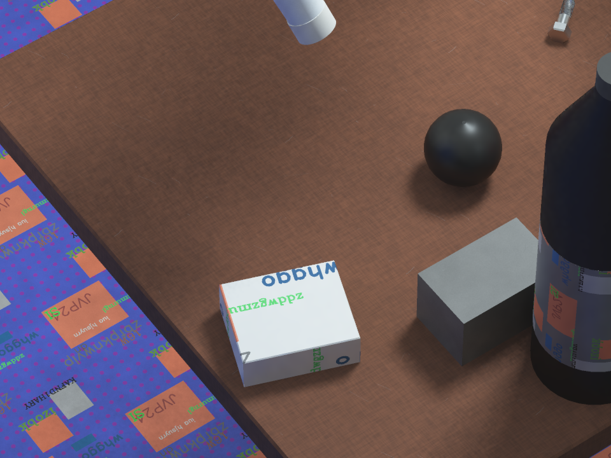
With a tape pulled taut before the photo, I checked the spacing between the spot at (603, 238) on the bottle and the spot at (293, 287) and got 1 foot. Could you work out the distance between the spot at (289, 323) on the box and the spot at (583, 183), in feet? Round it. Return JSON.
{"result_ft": 1}
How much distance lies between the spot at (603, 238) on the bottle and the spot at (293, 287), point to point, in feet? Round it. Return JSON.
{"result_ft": 1}
